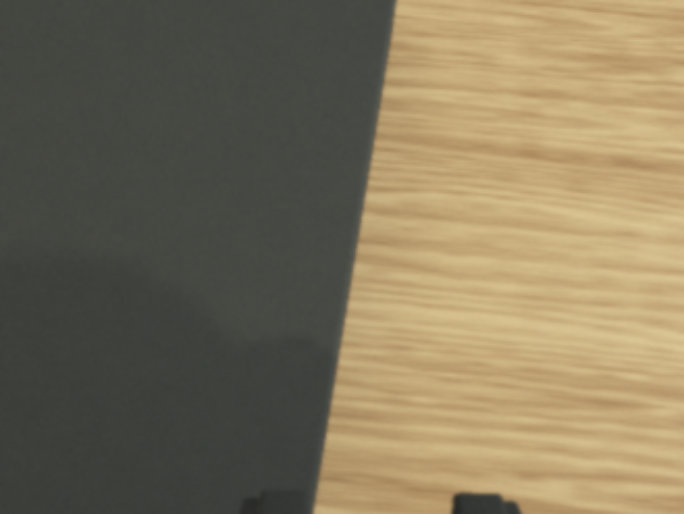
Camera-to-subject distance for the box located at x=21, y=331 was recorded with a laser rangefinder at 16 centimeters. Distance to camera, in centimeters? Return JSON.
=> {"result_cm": 16}
